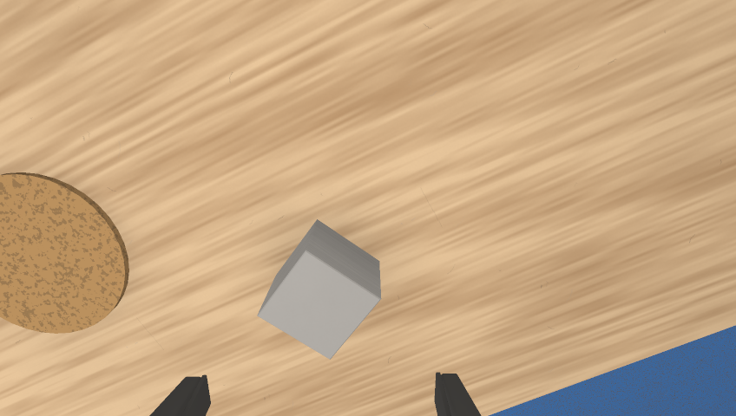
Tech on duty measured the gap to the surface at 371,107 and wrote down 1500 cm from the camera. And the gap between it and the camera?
About 19.5 cm, going by the photo. Is 1500 cm a typo?
